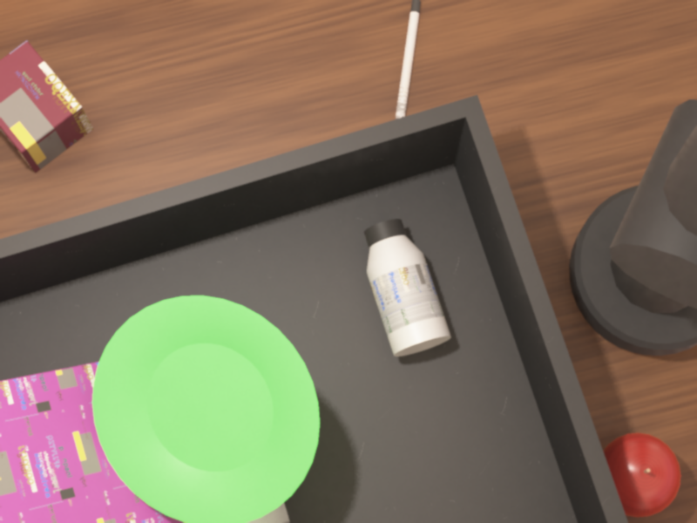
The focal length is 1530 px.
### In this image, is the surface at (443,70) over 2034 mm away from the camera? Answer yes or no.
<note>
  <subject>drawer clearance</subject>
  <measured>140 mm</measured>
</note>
no

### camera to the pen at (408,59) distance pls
1199 mm

